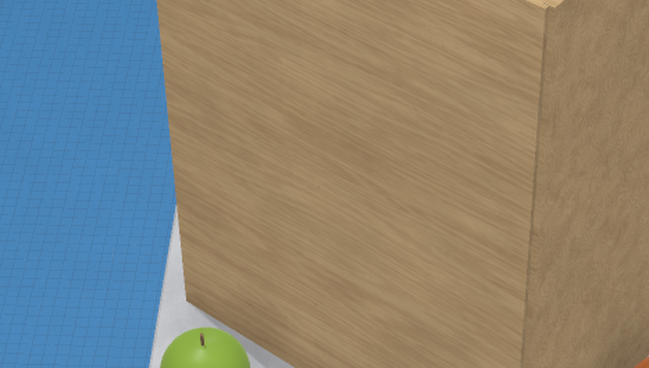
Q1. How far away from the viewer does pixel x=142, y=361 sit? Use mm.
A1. 2278

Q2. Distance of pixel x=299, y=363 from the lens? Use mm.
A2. 1411

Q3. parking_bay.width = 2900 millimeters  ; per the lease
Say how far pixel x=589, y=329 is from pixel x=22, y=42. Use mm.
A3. 1534

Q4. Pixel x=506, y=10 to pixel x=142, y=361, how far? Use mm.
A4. 1290

